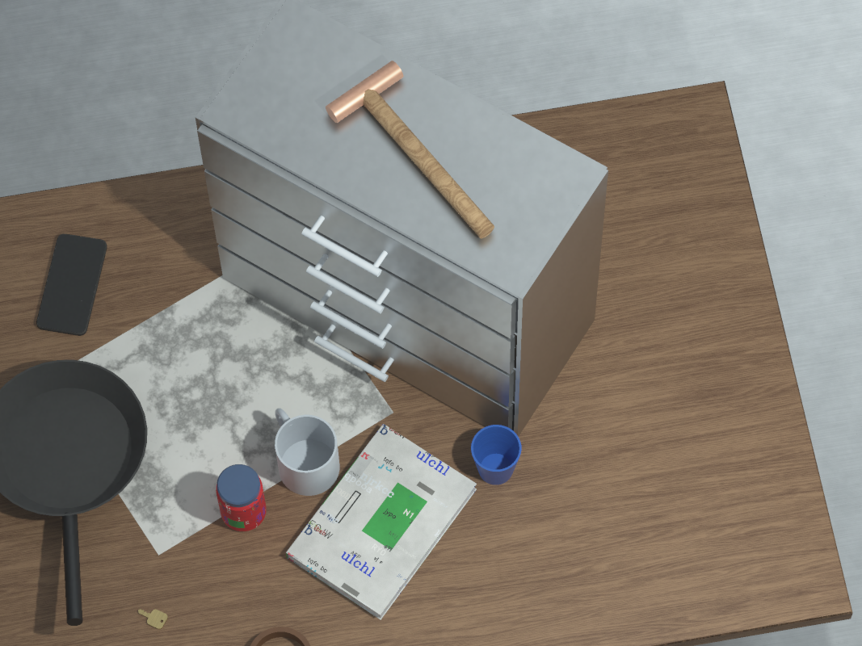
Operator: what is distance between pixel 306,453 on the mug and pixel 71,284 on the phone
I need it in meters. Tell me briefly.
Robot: roughly 0.44 m
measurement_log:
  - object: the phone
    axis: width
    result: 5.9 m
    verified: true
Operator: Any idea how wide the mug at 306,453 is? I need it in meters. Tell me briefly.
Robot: Maybe 0.09 m.
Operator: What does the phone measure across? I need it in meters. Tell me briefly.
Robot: That 5.9 m doesn't fit this picture. I'd estimate 0.08 m.
